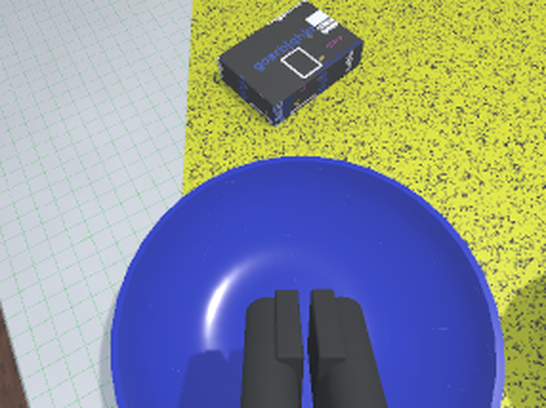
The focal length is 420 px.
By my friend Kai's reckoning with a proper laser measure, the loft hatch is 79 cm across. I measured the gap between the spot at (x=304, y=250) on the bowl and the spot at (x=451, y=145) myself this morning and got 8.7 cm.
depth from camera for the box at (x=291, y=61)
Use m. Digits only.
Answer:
0.202
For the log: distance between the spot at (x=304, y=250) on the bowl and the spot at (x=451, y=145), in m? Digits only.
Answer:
0.087
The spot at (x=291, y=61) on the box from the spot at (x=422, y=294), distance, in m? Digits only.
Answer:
0.12
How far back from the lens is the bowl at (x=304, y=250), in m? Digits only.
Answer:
0.172
